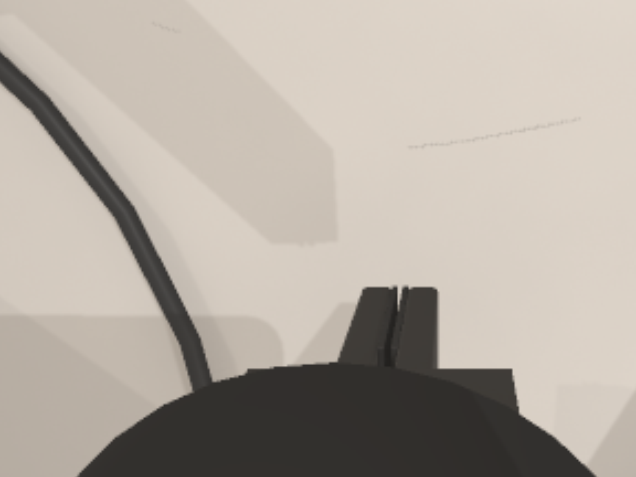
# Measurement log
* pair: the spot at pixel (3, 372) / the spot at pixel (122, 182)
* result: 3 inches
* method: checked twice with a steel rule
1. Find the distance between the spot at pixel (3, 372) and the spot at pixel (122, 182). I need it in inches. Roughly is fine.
3 inches.
